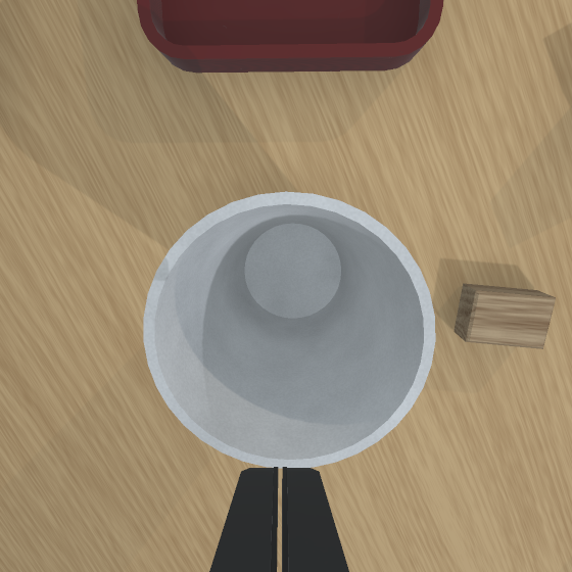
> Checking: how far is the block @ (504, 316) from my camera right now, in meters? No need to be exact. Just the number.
0.19
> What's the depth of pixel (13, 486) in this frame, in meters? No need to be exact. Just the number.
0.24
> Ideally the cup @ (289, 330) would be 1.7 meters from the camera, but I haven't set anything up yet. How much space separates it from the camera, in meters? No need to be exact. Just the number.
0.19
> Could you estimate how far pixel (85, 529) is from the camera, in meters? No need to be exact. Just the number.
0.25
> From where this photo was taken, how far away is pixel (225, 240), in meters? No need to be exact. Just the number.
0.14
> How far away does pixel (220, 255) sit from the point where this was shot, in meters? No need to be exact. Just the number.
0.15
